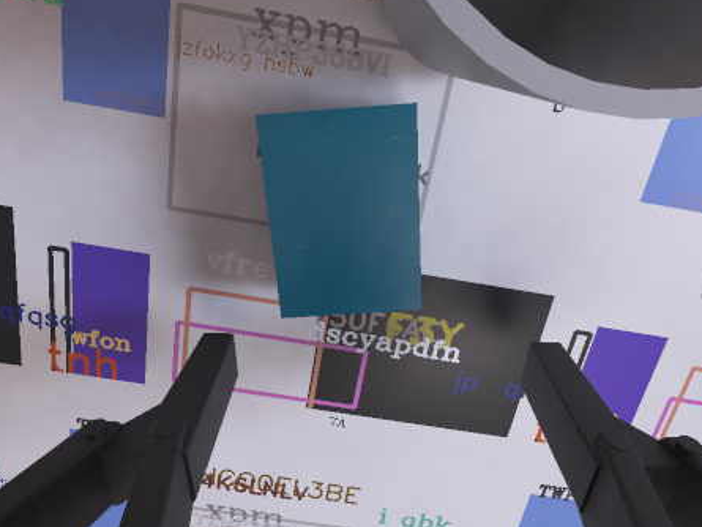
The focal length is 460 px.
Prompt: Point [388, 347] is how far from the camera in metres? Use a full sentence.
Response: The camera is separated from point [388, 347] by 0.16 m.

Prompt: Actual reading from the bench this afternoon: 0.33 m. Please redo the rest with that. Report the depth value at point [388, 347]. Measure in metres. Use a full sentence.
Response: In camera coordinates, point [388, 347] has a depth of 0.33 m.

